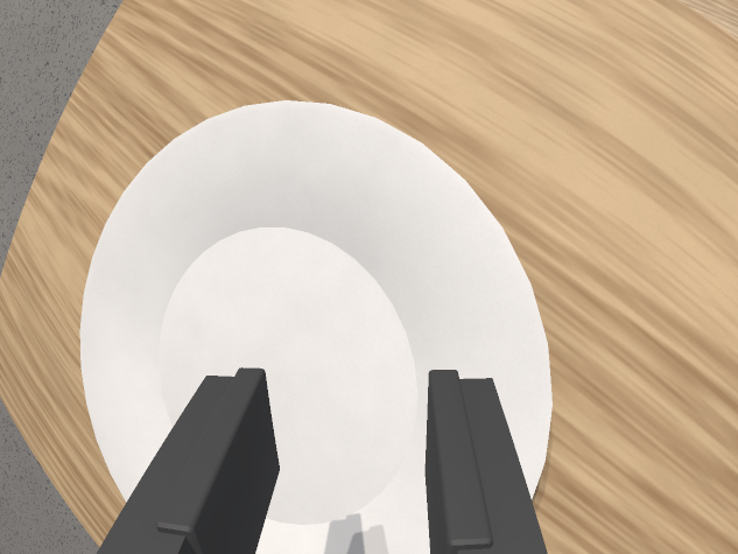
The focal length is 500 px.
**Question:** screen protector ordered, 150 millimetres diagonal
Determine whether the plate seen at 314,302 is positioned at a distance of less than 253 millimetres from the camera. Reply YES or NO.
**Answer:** YES

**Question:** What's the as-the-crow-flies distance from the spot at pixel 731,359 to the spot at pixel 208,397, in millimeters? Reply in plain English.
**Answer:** Roughly 144 millimetres in a straight line.

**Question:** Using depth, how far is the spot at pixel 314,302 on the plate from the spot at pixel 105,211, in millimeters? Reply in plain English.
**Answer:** Straight line: 125 millimetres.

